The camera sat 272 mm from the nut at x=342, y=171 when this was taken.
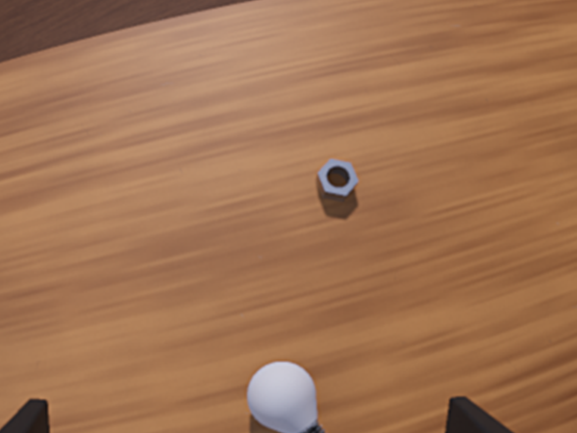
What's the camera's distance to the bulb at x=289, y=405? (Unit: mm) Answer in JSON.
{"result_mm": 214}
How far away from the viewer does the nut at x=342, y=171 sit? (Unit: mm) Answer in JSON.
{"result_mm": 272}
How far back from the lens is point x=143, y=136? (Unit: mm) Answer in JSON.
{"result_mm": 274}
